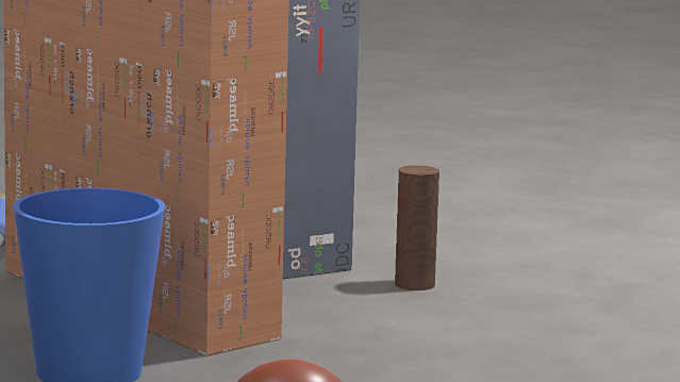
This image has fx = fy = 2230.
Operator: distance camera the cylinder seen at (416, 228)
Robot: 134 cm
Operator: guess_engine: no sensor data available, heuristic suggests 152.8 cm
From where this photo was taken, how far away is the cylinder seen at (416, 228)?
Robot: 134 cm
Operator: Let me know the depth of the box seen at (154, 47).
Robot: 121.2 cm
